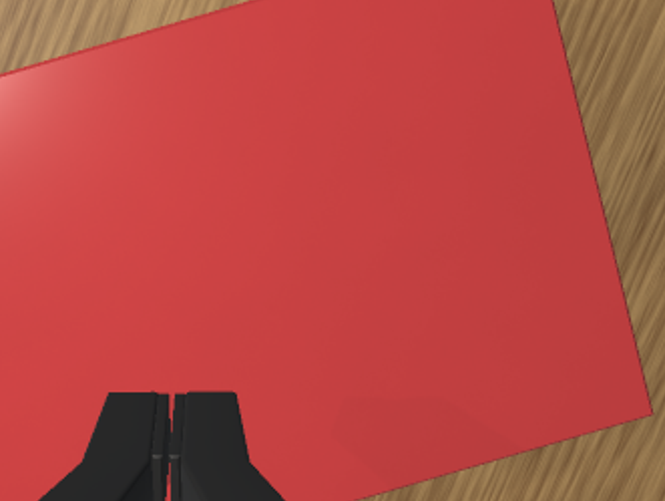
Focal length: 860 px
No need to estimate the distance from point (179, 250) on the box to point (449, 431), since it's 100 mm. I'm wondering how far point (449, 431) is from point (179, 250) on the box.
100 mm
